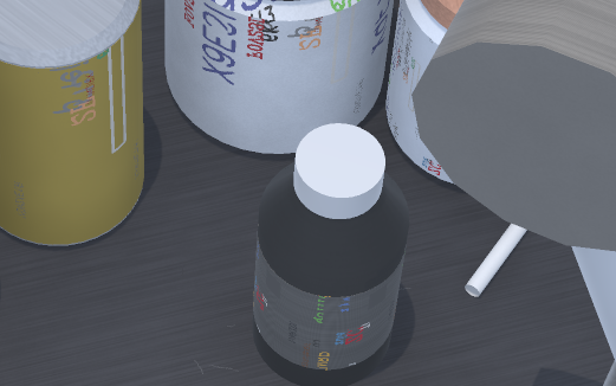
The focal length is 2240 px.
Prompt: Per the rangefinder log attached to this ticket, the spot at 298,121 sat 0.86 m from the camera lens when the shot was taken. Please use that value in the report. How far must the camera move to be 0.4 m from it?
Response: 0.46 m

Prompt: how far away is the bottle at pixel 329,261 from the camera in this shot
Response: 0.76 m

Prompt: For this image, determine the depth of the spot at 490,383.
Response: 0.832 m

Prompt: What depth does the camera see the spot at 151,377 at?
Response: 0.826 m

